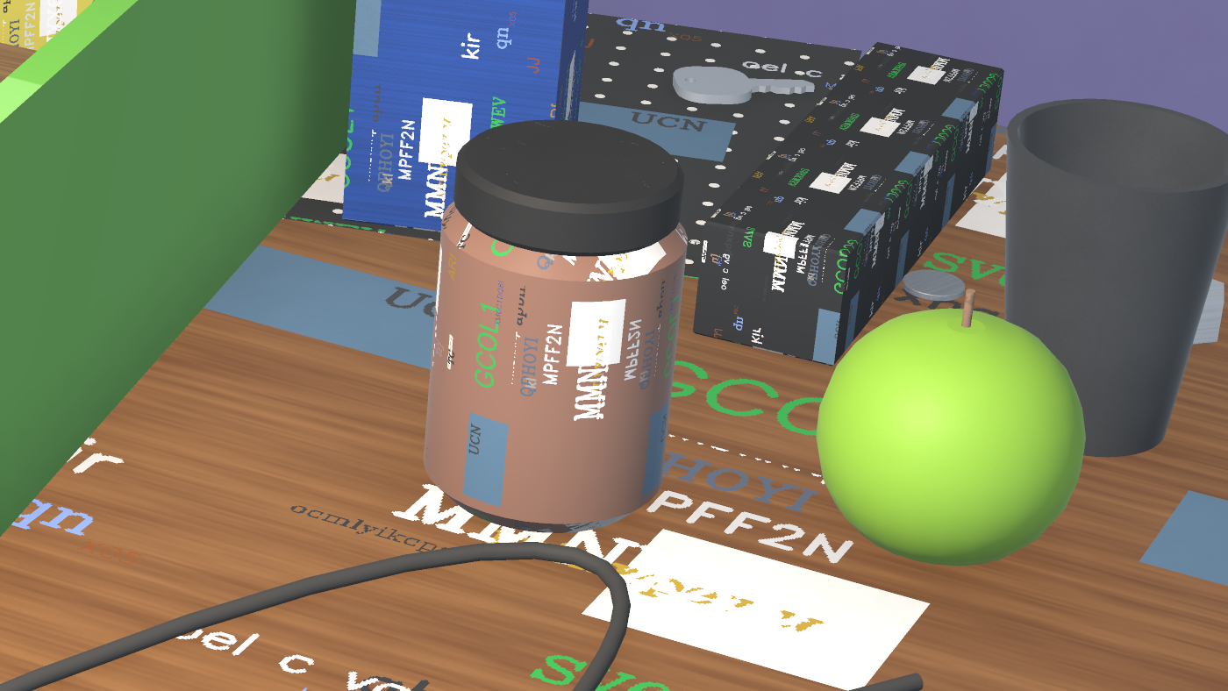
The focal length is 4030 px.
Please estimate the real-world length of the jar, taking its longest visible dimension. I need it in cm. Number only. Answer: 11.1
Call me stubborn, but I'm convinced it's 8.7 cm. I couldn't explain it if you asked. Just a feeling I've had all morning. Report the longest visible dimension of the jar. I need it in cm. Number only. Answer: 11.1
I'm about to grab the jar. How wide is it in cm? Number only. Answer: 6.5
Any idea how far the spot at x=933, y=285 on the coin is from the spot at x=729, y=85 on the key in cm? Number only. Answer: 16.3
